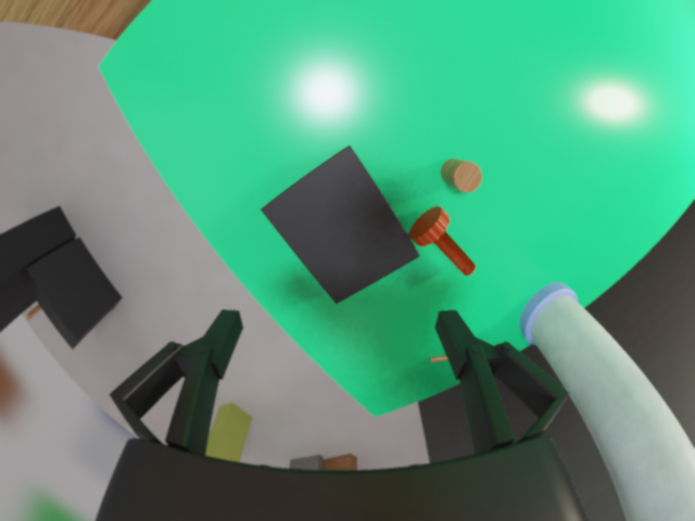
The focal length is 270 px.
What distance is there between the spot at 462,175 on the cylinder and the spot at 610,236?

27.4 cm

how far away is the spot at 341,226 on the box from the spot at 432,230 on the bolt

7.4 cm

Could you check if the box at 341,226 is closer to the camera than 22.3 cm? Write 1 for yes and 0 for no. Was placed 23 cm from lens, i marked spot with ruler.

0

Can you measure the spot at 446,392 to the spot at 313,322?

55.5 cm

